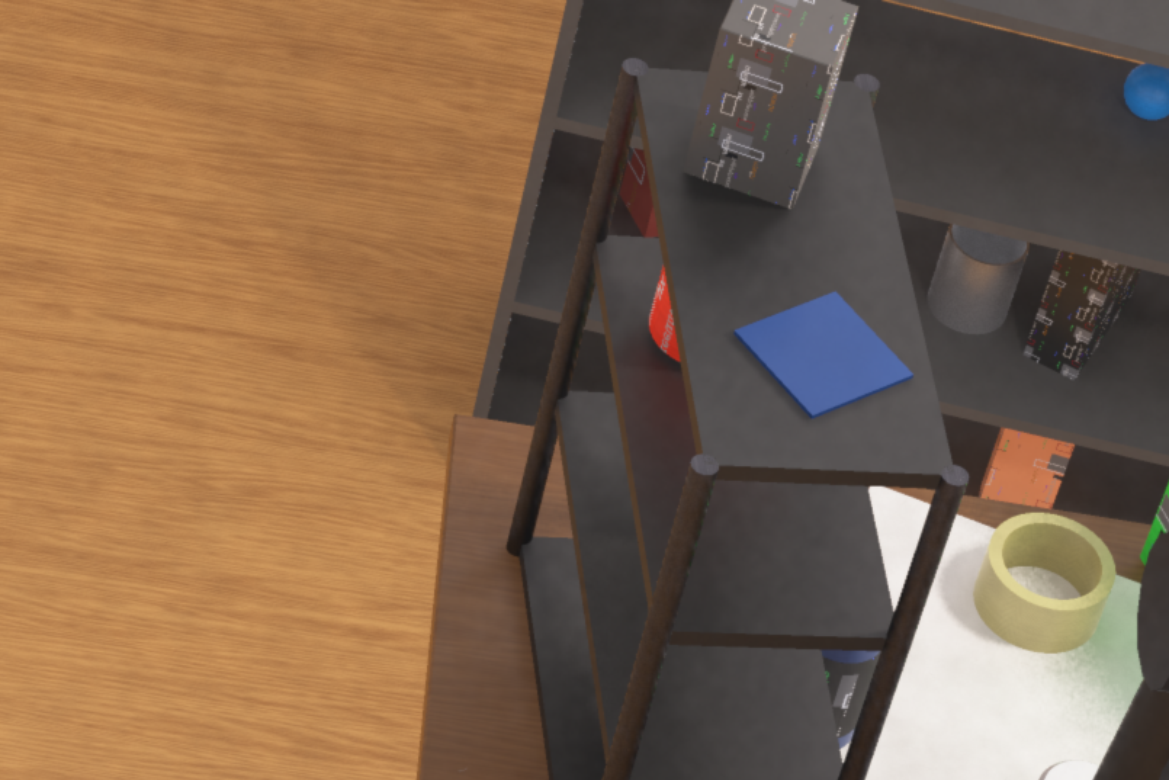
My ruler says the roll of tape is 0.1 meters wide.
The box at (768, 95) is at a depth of 3 meters.
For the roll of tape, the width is 0.1 meters.
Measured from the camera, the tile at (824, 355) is 3 meters away.
